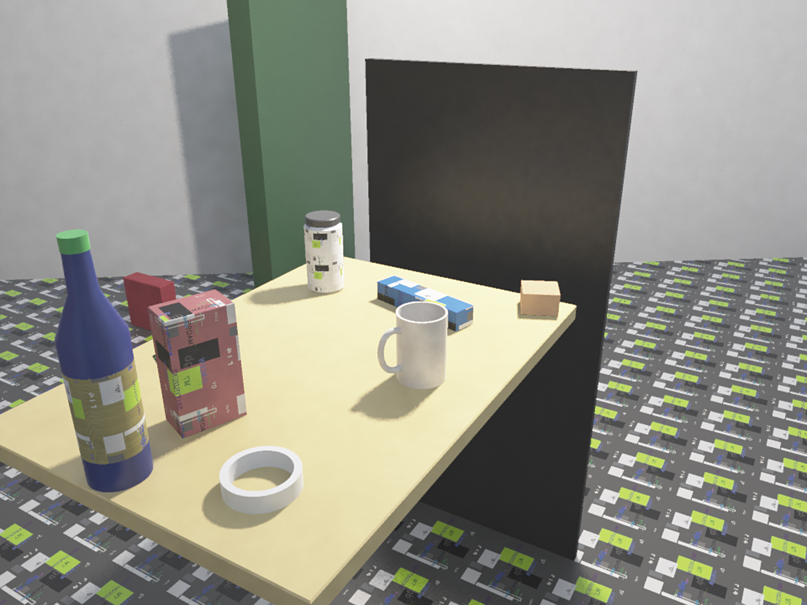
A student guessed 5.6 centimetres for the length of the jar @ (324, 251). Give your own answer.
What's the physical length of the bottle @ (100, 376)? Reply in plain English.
Approximately 30.6 centimetres.
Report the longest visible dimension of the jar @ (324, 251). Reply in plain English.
Maybe 15.8 centimetres.
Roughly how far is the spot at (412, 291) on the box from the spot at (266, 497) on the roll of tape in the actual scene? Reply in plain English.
The distance is about 56.8 centimetres.
